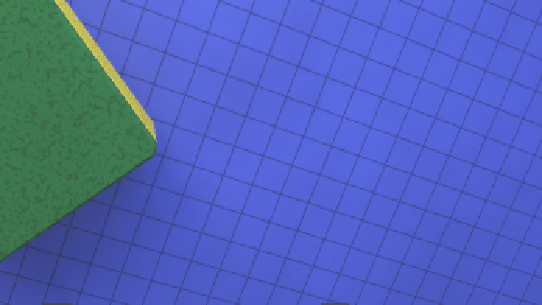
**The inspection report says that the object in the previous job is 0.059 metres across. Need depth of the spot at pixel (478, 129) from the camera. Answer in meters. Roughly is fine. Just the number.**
0.21

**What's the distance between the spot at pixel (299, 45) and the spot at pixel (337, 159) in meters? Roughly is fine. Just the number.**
0.05

